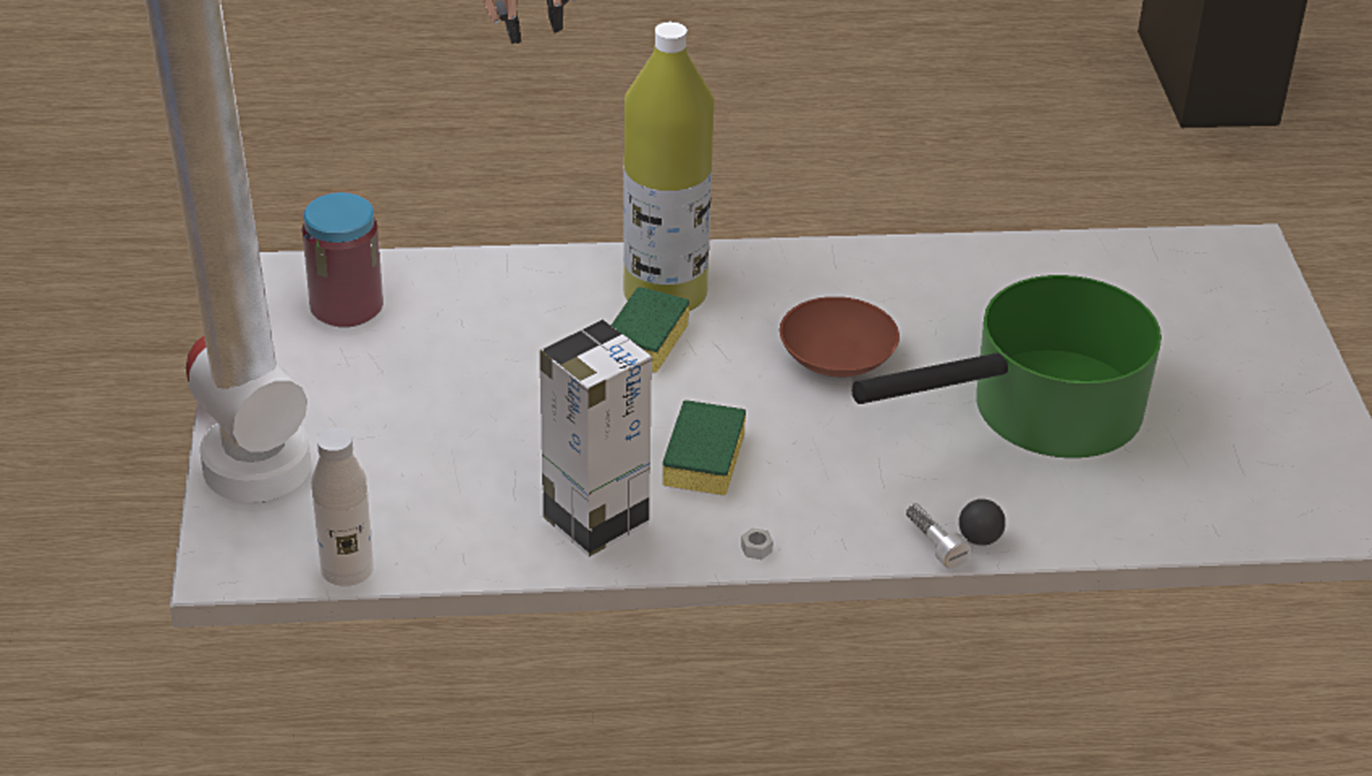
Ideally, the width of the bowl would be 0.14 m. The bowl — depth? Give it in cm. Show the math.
Physical size ≈ 11.9 cm
Endpoints: (780, 336), (898, 336)
Size in pixels = 898 − 780 = 118 px
Focal length ≈ 2290 px
Distance = focal length × physical size / size in pixels = 2290 × 11.9 / 118 = 230.9 cm
